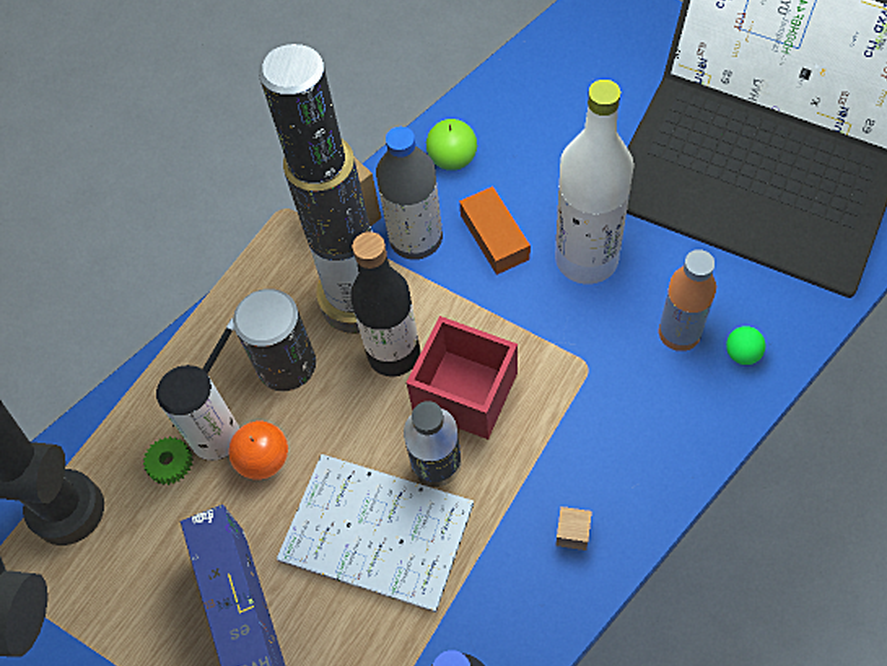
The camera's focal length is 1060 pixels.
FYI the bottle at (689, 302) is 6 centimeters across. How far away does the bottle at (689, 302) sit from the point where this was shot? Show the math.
Actual span ≈ 6.0 cm (your figure)
Edge pixels: (668, 293), (710, 307)
Span in the image = √((710 − 668)² + (307 − 293)²) = 44 px
Depth = focal length × actual span / span in the image = 1060 × 6.0 / 44 = 144.5 cm
